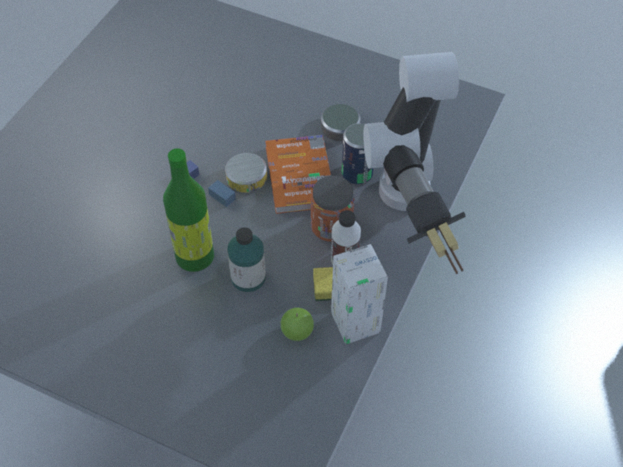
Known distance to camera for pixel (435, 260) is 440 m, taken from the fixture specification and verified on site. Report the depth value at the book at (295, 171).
1.84 m
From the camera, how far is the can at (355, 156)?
1.77 m
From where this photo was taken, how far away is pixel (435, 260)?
It looks closer to 2.46 m, so I'd double-check that 440 m.
